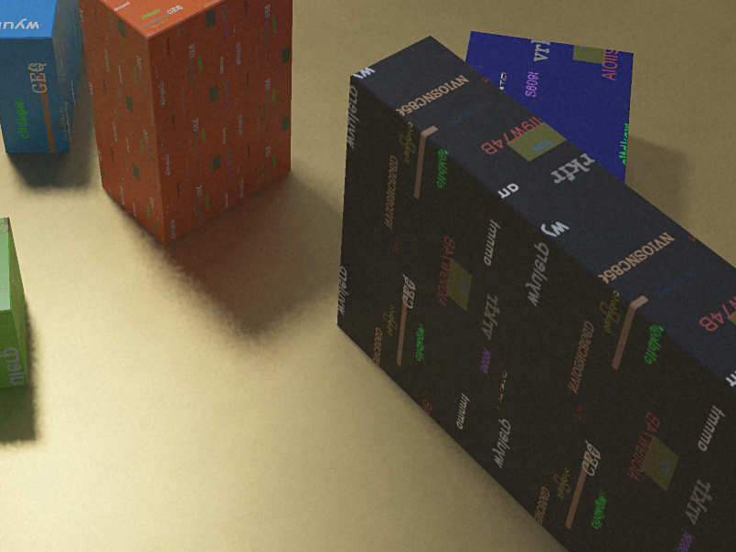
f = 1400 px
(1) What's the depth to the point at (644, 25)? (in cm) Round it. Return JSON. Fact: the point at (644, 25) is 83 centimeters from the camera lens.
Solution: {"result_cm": 83}
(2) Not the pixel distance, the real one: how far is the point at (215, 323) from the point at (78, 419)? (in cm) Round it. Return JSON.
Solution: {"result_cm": 8}
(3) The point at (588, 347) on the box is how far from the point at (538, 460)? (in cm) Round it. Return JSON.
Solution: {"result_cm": 8}
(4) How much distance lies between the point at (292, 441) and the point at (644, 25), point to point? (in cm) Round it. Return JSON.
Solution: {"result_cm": 36}
